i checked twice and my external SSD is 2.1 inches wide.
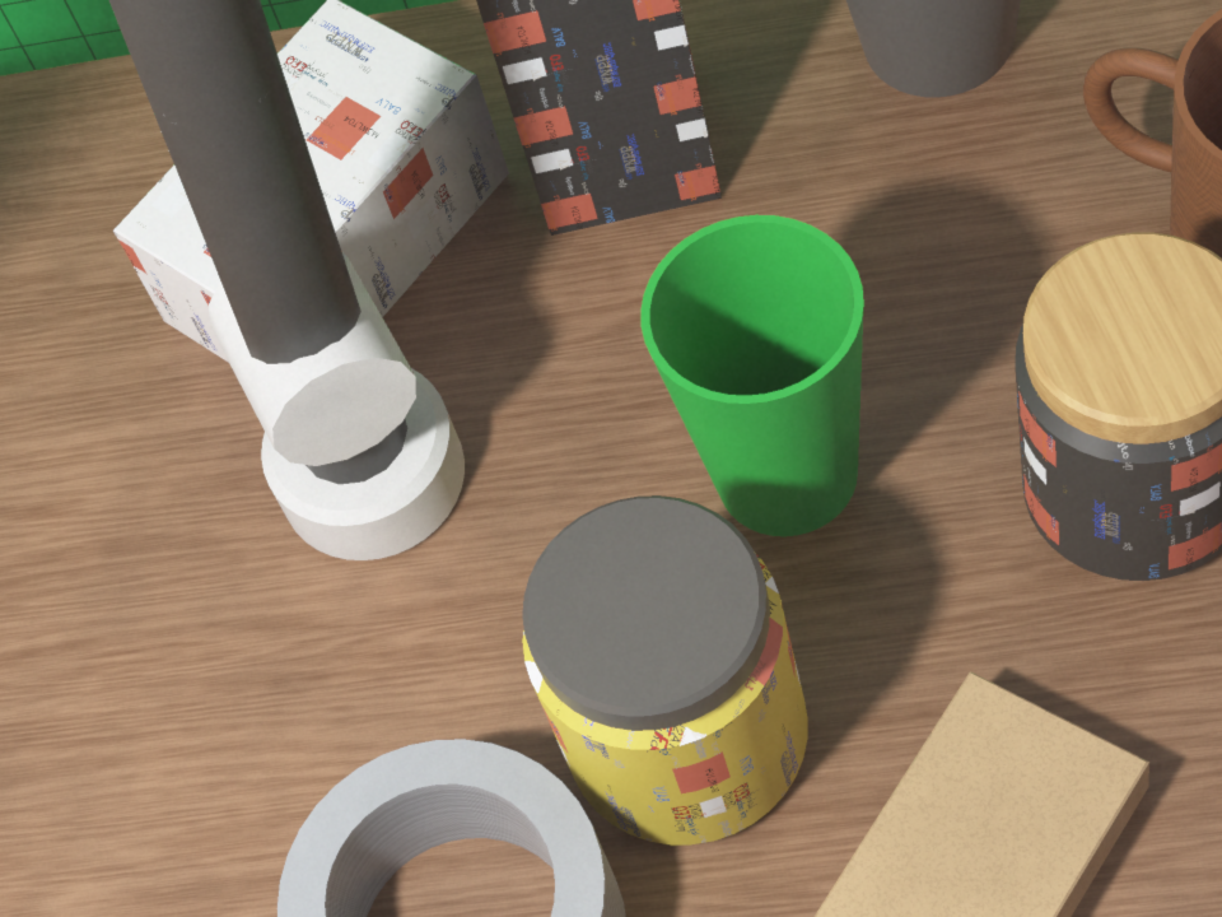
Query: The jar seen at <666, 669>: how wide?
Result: Approximately 3.1 inches
